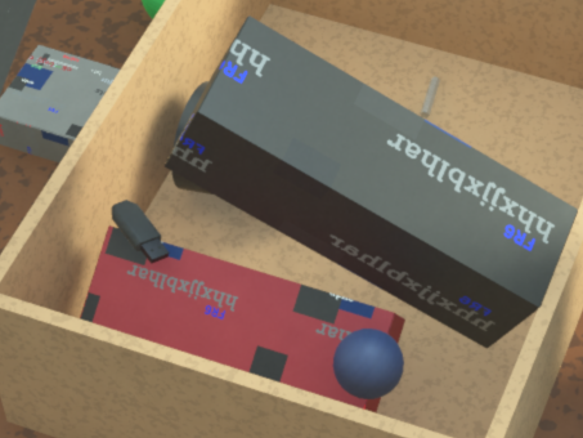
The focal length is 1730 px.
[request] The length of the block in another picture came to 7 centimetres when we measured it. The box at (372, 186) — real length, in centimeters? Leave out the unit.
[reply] 21.4
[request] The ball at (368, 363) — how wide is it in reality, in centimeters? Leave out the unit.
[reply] 3.8
